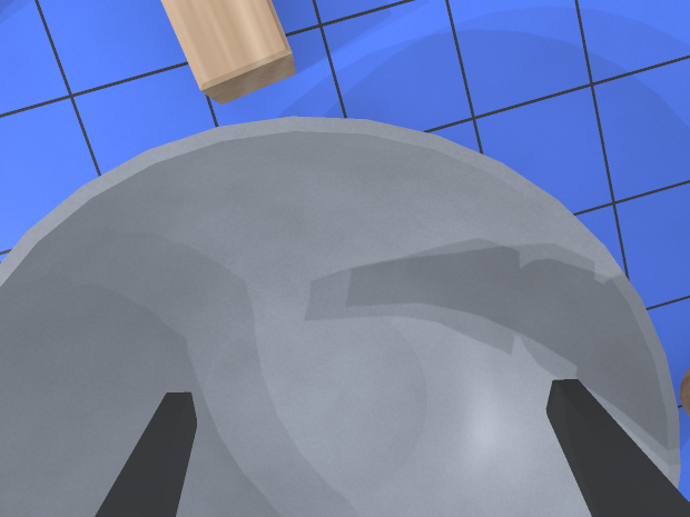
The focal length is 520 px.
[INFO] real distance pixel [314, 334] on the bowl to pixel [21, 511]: 9.1 centimeters
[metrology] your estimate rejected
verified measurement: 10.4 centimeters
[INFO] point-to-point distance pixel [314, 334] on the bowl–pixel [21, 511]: 10.4 centimeters
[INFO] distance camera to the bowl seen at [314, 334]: 19 centimeters
